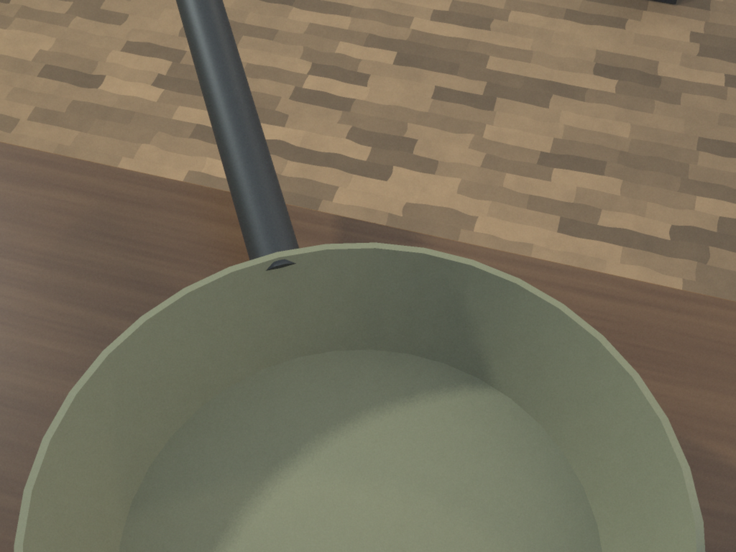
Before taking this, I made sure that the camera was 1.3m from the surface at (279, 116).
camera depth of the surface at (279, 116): 1.3m
